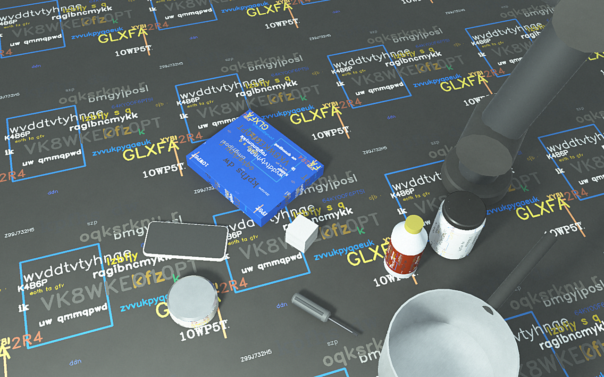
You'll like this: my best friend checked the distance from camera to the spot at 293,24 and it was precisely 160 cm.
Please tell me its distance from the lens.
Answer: 160 cm
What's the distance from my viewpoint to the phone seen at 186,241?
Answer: 122.9 cm
